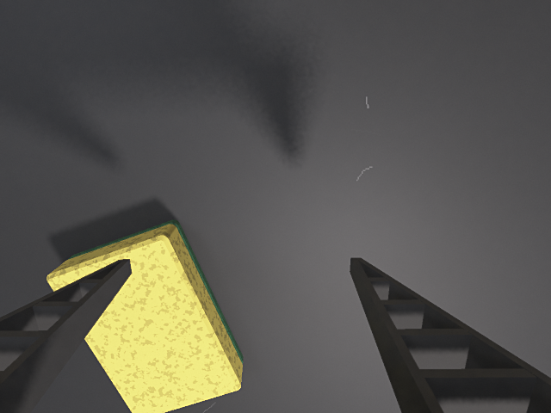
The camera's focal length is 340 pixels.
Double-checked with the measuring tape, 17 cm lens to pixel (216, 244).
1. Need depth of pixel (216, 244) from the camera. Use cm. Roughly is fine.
17 cm.
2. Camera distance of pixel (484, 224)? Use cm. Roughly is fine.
Approximately 17 cm.
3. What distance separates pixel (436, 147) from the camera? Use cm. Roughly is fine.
Approximately 16 cm.
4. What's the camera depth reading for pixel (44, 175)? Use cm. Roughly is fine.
Approximately 16 cm.
